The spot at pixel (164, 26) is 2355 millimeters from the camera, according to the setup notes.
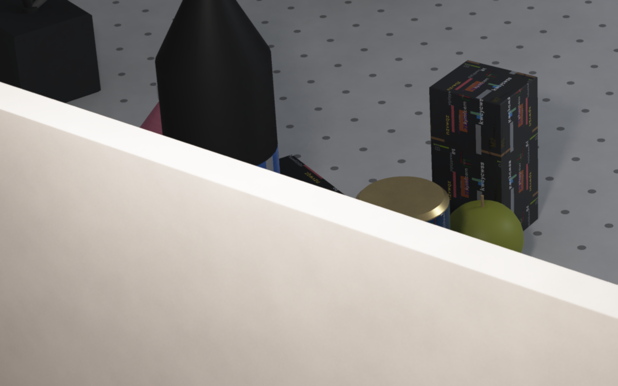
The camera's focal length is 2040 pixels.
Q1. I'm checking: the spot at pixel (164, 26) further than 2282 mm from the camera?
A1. Yep

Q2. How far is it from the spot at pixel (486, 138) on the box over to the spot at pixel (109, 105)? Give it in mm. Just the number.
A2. 518

